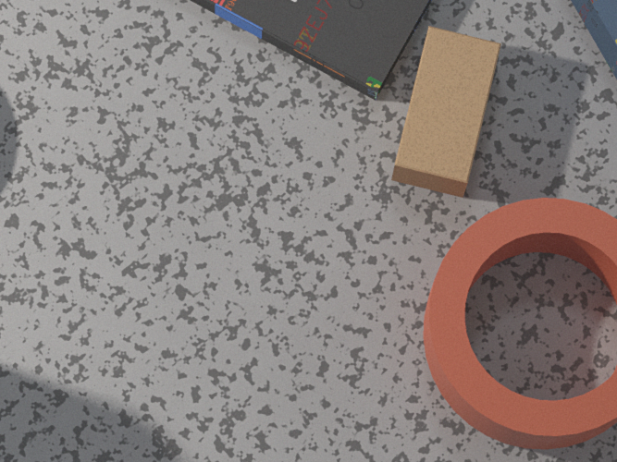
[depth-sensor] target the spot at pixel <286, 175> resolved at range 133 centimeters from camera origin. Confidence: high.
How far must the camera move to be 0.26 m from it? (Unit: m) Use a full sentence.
That would be 1.07 m.

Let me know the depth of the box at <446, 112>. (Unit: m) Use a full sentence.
The depth of the box at <446, 112> is 1.3 m.

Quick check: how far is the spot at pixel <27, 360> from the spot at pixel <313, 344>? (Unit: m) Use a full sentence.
Between the spot at pixel <27, 360> and the spot at pixel <313, 344>, the distance is 0.12 m.

